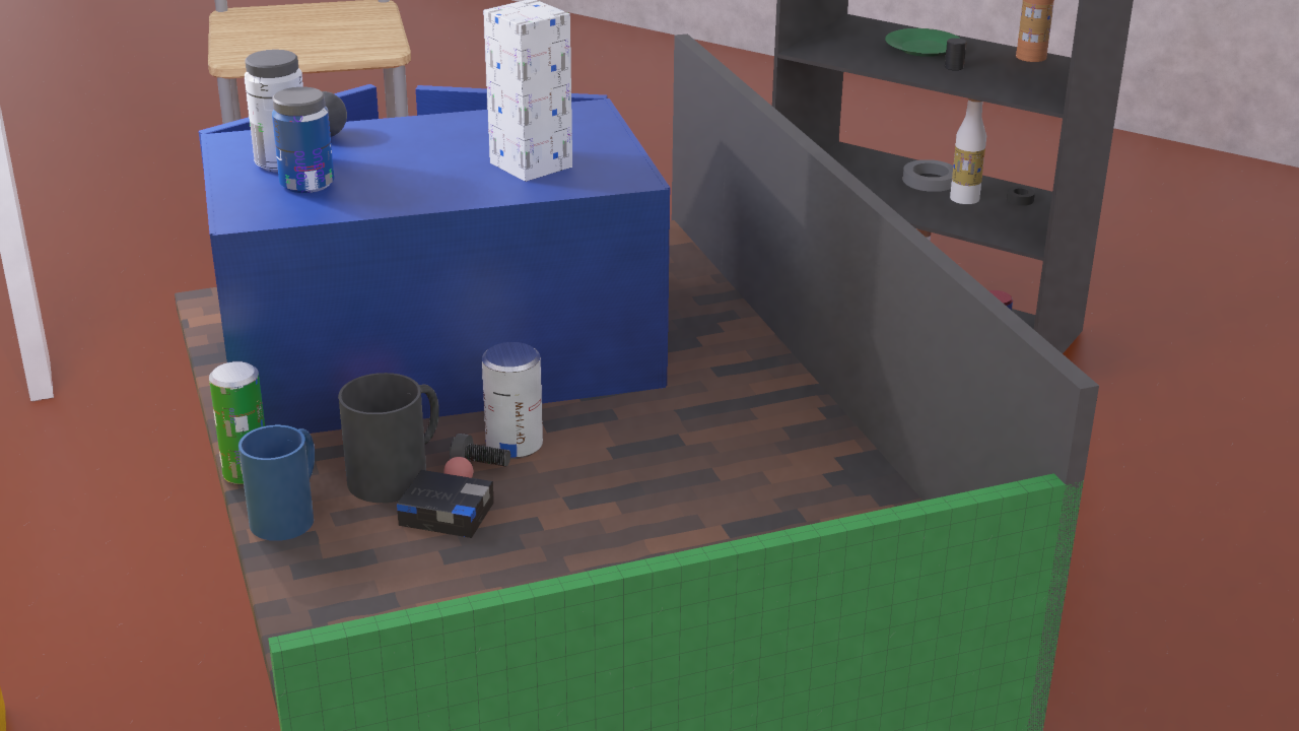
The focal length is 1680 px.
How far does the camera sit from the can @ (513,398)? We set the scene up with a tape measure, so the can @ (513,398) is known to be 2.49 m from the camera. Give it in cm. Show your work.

Depth: about 249.0 cm (given)
So the depth is 249.0 cm.
